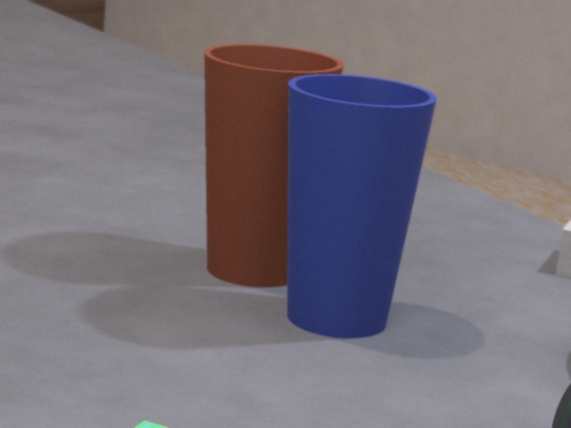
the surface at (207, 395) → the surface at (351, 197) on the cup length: 4.4 in
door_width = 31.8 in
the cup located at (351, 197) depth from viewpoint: 24.7 in
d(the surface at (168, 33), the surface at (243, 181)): 162.1 in
